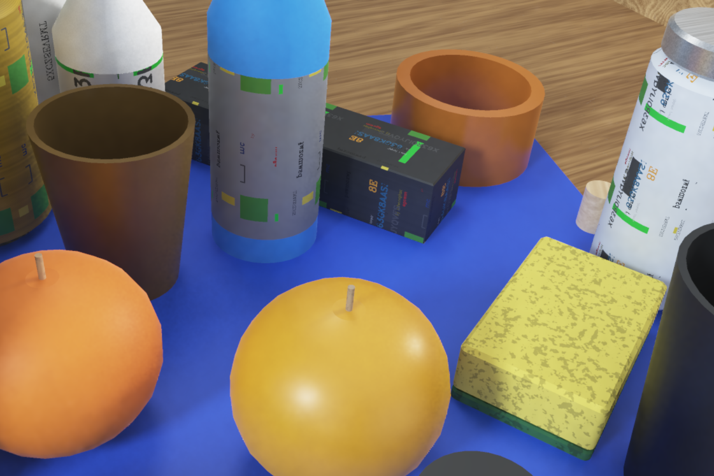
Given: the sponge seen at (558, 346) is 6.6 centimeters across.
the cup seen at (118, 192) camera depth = 35.2 centimeters.
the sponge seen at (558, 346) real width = 6.6 centimeters.
